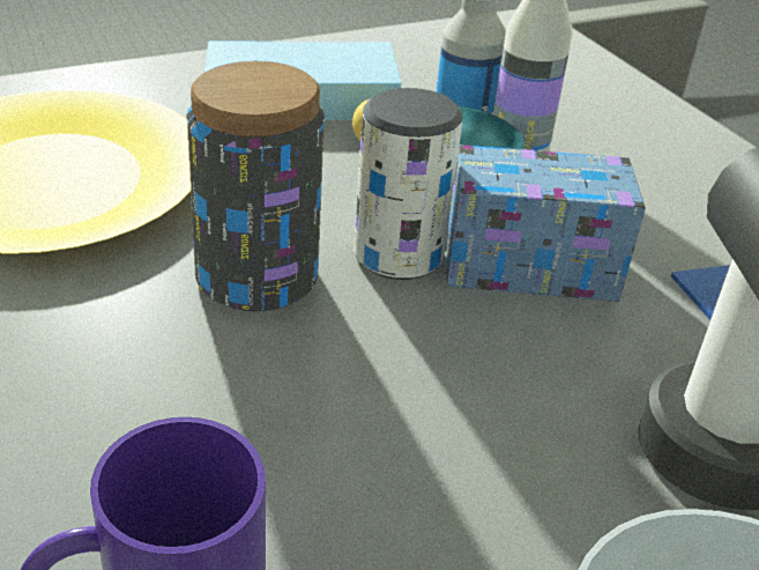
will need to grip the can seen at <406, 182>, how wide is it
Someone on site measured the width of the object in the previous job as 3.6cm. 6.4cm
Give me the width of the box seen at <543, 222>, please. 12.2cm
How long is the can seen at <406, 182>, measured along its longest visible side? 13.3cm
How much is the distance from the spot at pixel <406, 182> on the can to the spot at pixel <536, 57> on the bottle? 20.5cm
